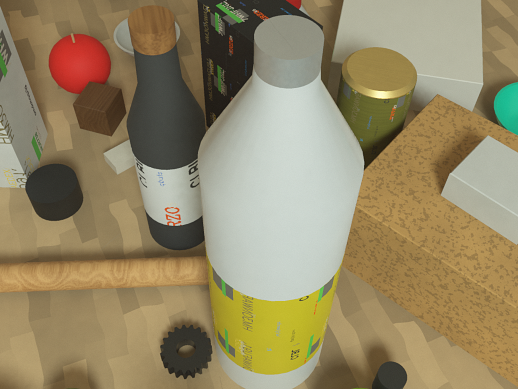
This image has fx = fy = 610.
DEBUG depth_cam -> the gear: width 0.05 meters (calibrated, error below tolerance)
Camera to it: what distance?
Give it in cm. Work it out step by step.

Actual span = 5.0 cm (given)
Edge pixels: (160, 357), (211, 346)
Span in pixels = √((211 - 160)² + (357 - 346)²) = 52 px
Depth = focal length × actual span / span in pixels = 610 × 5.0 / 52 = 58.7 cm
